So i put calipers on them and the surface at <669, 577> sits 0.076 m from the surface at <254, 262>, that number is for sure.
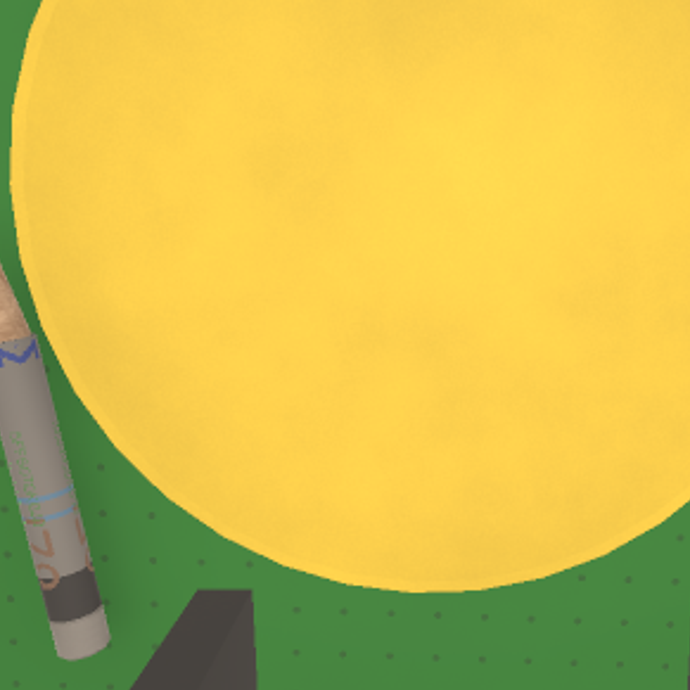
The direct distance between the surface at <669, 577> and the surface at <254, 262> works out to 0.076 m.
